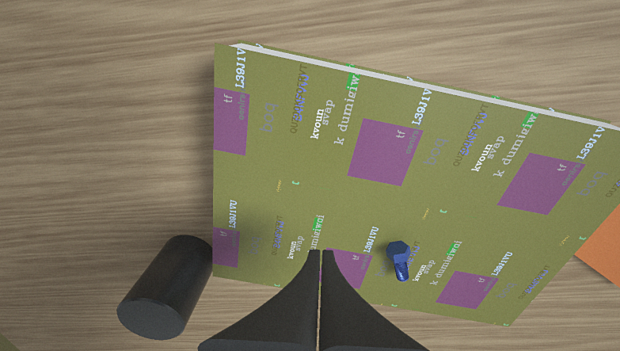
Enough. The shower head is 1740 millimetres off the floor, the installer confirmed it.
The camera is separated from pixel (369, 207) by 157 millimetres.
